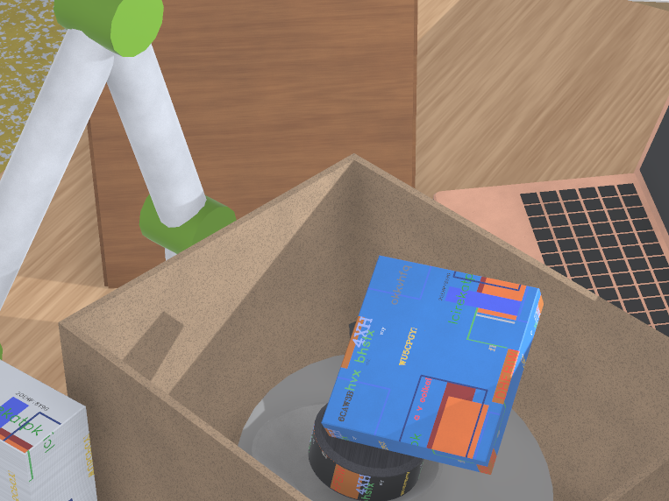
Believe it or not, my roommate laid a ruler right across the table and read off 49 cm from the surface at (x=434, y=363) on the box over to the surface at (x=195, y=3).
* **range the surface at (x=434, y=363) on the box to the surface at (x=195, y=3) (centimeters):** 49
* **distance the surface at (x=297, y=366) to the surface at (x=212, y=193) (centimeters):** 23
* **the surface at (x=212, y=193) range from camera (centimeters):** 214
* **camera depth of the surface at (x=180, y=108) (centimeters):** 207
